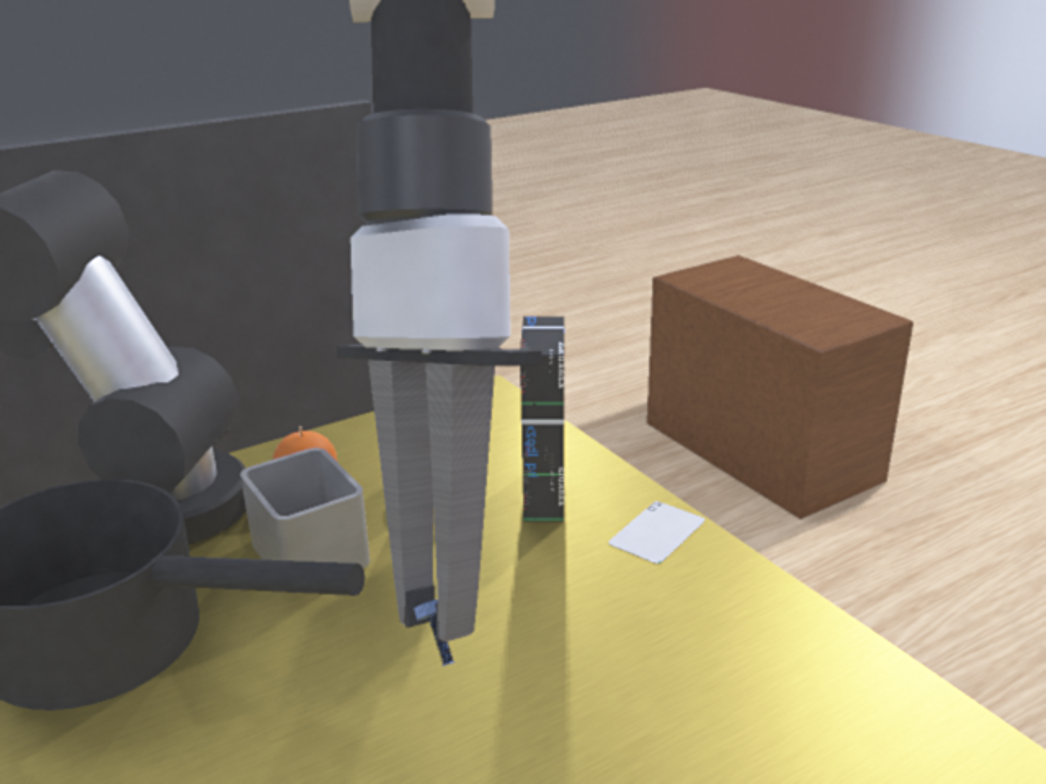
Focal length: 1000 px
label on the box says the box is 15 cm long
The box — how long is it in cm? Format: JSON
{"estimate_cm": 15}
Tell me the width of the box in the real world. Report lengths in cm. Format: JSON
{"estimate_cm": 3}
